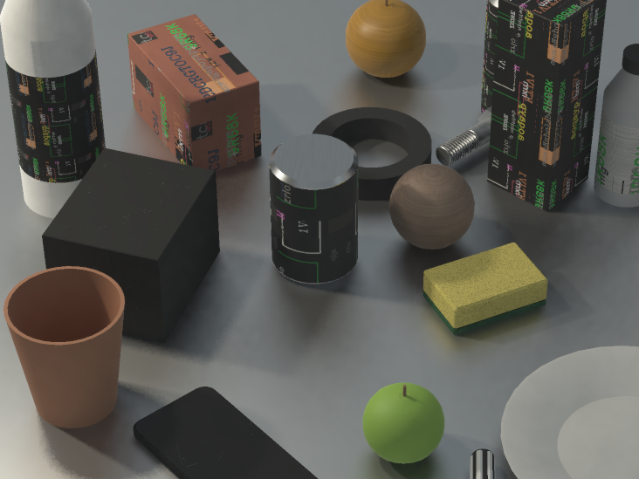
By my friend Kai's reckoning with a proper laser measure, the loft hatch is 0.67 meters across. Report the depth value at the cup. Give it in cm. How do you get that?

Physical span ~ 8.0 cm
Edges: (21, 363), (121, 329)
Span in pixels = sqrt((121 - 21)**2 + (363 - 329)**2) = 106 px
Focal length ~ 1950 px
Depth = focal length * physical span / span in pixels = 1950 * 8.0 / 106 = 147.2 cm
